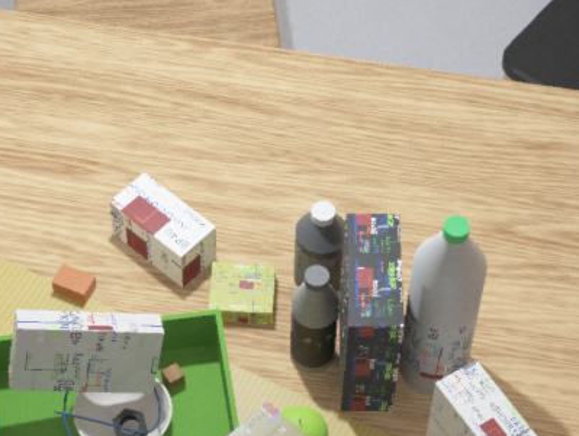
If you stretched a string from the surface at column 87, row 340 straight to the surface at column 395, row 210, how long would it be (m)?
I get 0.51 metres.
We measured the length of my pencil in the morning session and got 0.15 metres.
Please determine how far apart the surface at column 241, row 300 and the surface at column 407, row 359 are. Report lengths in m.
The distance is about 0.23 metres.
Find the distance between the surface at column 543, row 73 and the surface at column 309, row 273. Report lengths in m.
Around 0.93 metres, point to point.
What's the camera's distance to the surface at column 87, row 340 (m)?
Around 2.05 metres.
